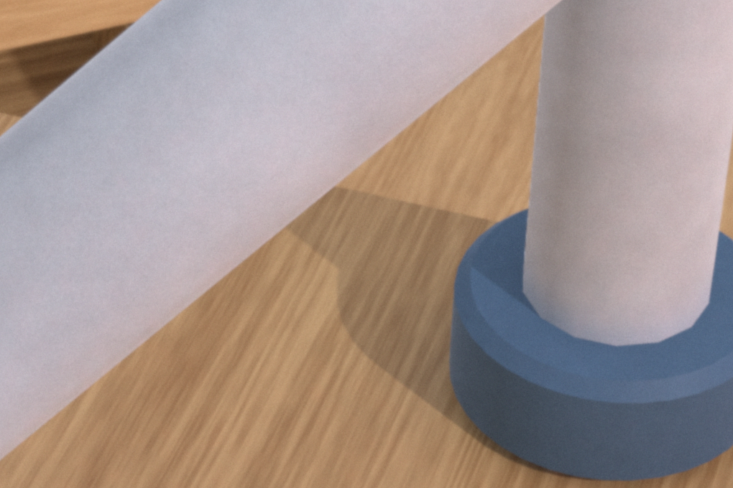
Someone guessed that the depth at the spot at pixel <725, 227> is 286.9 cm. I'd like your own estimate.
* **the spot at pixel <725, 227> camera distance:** 212.4 cm
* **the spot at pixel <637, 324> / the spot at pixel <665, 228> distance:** 3.1 cm
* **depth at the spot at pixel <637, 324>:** 69.6 cm
